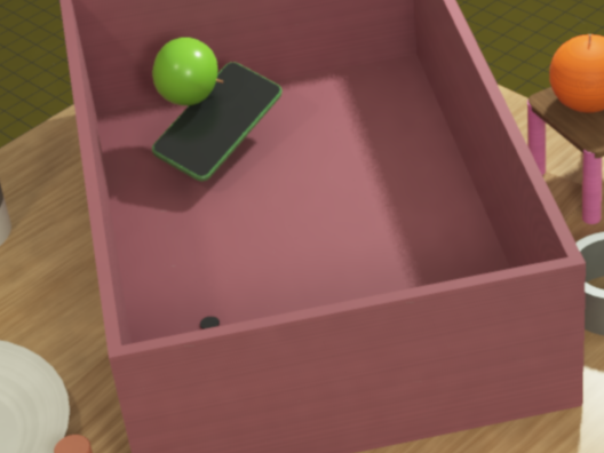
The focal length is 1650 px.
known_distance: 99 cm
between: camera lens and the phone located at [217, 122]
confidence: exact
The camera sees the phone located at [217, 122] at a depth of 99 cm.
